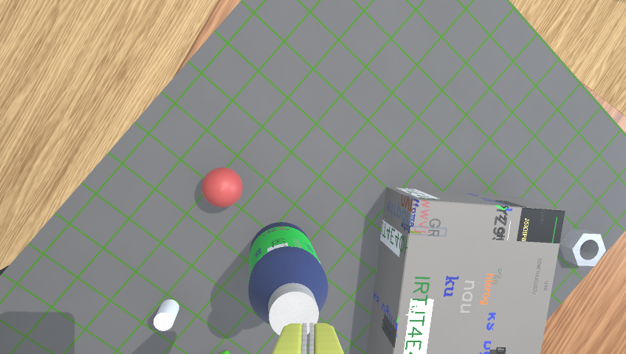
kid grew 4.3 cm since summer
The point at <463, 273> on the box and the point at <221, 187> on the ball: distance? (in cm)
approx. 20.2 cm
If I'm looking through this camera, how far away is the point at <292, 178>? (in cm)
approx. 34.8 cm
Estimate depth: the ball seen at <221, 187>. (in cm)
approx. 30.8 cm
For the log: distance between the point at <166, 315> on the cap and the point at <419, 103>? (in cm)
approx. 28.1 cm
